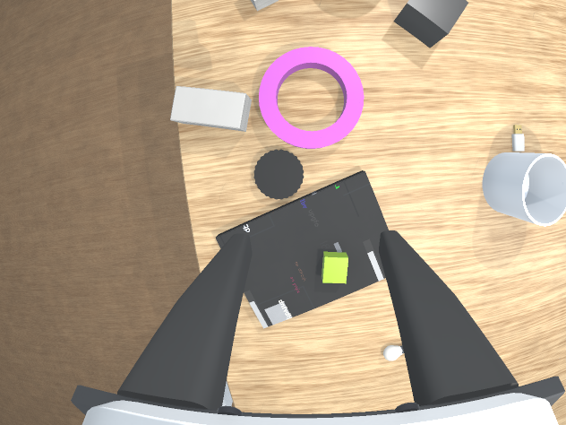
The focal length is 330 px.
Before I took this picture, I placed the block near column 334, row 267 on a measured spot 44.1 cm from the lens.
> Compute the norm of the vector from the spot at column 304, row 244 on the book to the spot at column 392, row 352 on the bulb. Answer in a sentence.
In the real scene, the spot at column 304, row 244 on the book and the spot at column 392, row 352 on the bulb are separated by 23.7 cm, point to point.
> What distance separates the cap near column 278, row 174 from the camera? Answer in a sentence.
Seen from the camera, the cap near column 278, row 174 lies at a depth of 45.5 cm.
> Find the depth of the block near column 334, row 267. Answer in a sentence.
The camera depth at the block near column 334, row 267 is 44.1 cm.
